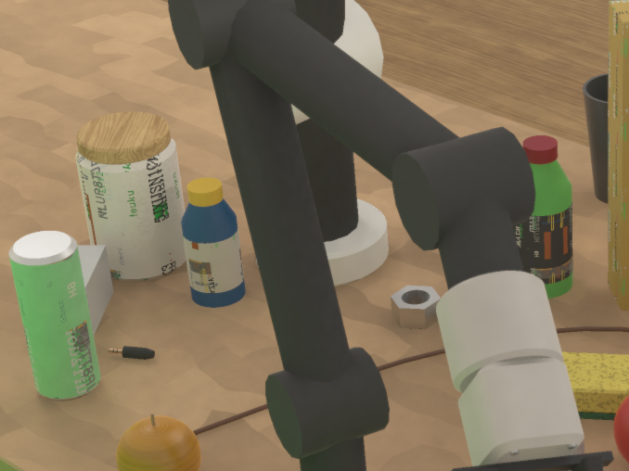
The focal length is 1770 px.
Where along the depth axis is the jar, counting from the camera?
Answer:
1.56m.
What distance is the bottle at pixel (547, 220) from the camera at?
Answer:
1.53m.
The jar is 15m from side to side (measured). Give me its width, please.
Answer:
Roughly 0.09m. The 15m figure must have the wrong number or unit.
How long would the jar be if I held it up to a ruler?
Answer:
0.15m.
